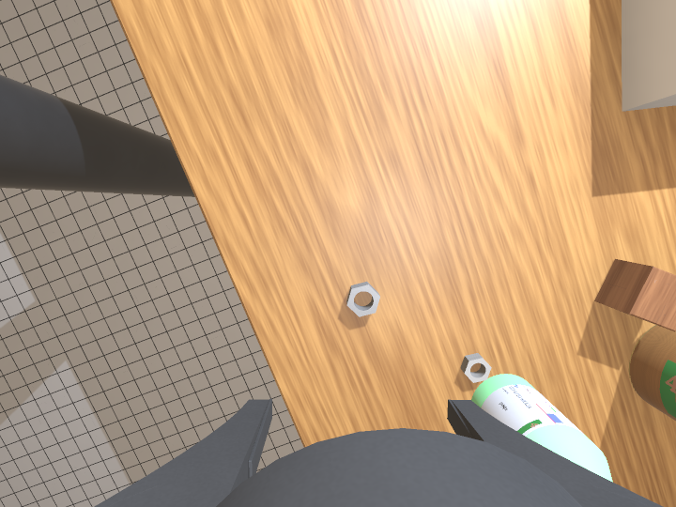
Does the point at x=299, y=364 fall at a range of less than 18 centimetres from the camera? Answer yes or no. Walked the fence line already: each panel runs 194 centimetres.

No

